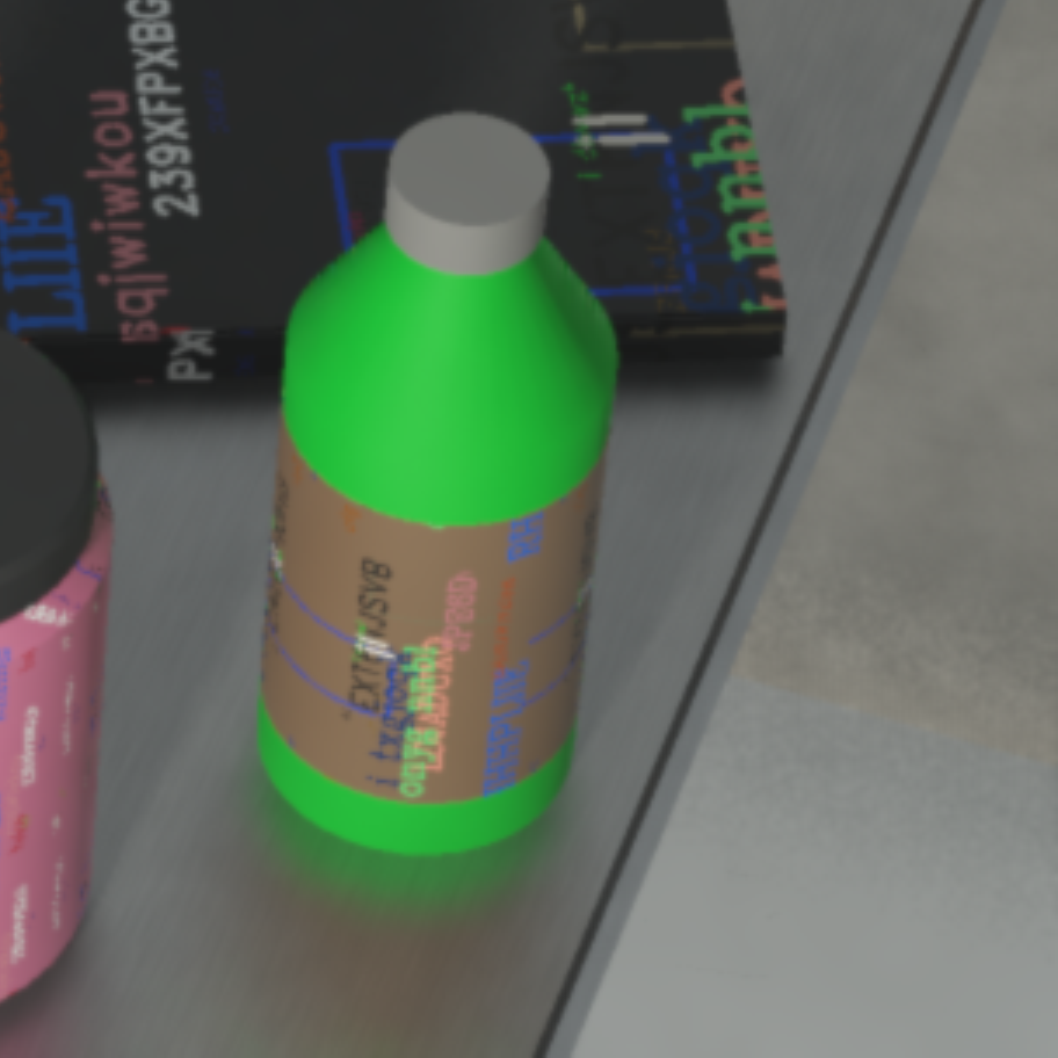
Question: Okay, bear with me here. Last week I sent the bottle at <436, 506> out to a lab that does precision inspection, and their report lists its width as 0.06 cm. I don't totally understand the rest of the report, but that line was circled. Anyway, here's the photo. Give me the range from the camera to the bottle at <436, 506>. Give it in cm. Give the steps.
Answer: 0.06 cm can't be right, so I'll go by the picture.
Real size ≈ 6.2 cm
Edge pixels: (275, 470), (601, 497)
Size in pixels = sqrt((601 - 275)^2 + (497 - 470)^2) = 327 px
Focal length ≈ 10100 px
Depth = focal length * real size / size in pixels = 10100 * 6.2 / 327 = 191.5 cm
